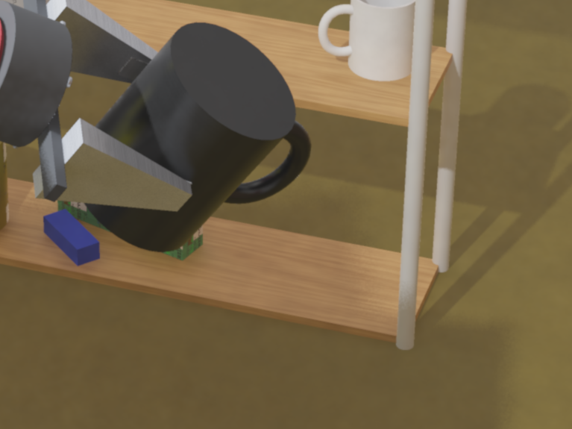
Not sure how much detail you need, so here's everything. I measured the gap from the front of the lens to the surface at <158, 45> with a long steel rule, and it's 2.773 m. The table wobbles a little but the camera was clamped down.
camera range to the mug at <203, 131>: 1.097 m
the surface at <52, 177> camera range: 1.064 m
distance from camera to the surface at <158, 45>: 2.773 m
